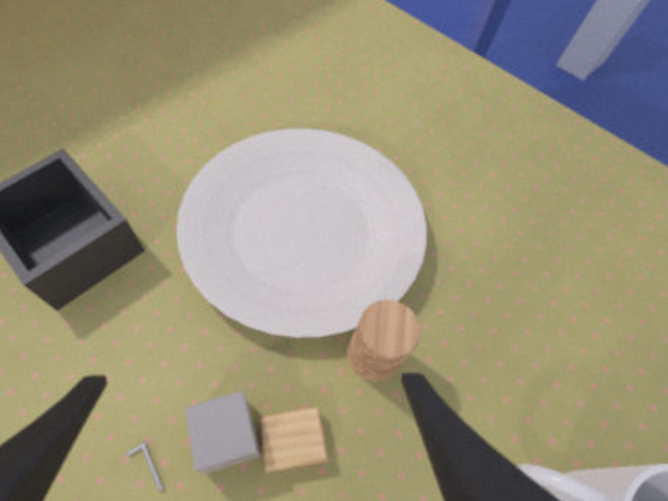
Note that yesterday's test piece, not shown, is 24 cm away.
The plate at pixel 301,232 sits 37 cm from the camera.
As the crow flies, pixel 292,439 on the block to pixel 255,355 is 7 cm.
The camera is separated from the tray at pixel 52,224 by 35 cm.
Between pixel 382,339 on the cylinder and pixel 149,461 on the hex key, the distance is 18 cm.
